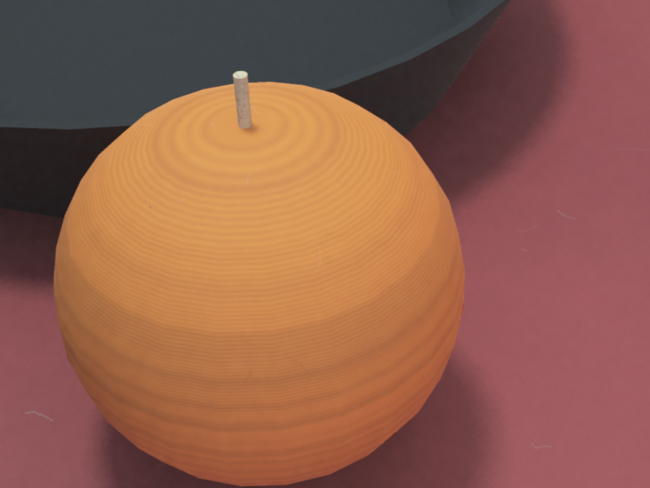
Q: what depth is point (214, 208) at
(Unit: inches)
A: 7.4 in.
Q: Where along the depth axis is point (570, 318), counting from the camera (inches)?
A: 10.4 in.
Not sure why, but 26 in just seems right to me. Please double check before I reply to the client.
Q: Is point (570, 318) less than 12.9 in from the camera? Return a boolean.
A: True
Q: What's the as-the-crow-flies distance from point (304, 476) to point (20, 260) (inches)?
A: 4.5 in.
